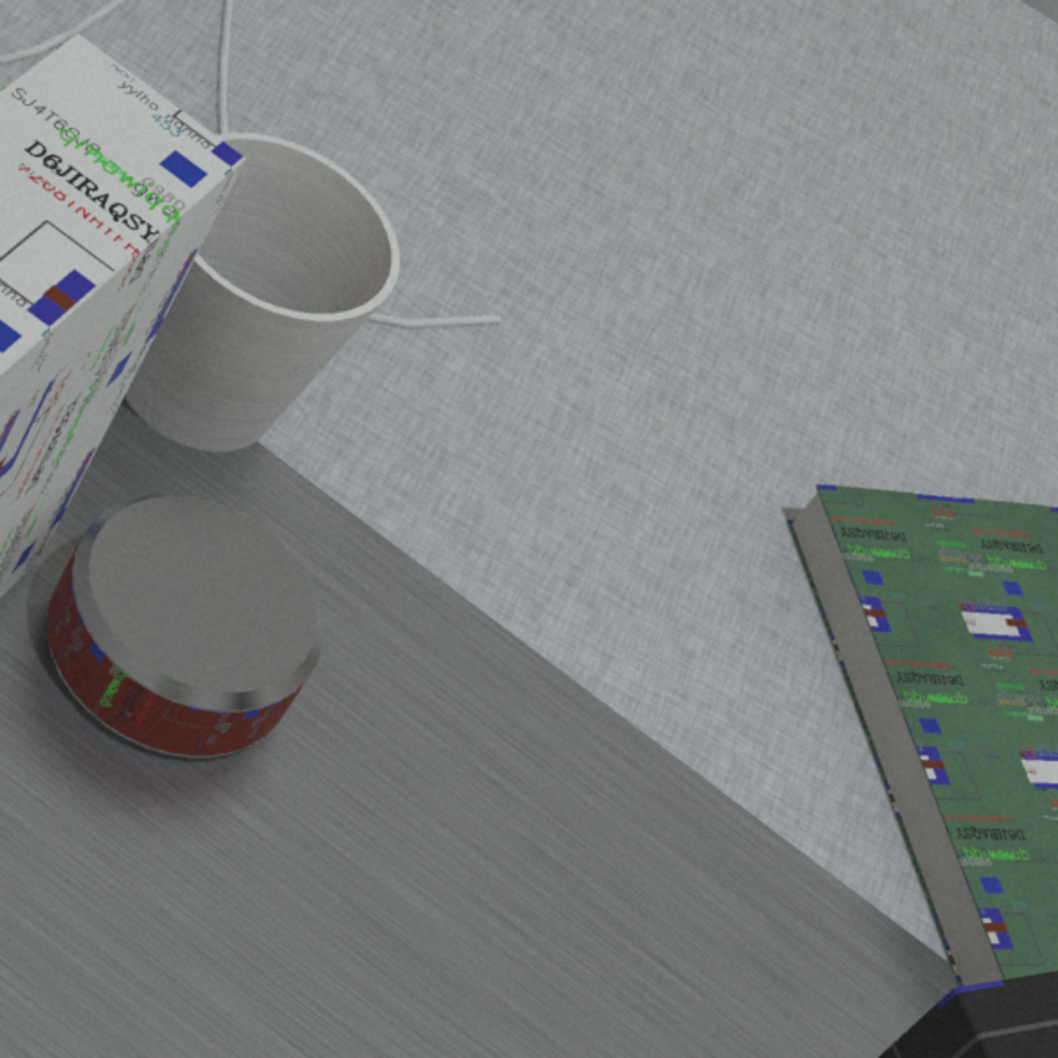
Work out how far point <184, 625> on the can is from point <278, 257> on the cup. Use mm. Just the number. 169
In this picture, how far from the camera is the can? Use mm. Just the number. 869
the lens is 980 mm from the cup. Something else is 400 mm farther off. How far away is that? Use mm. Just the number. 1380
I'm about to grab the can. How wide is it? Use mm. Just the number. 83
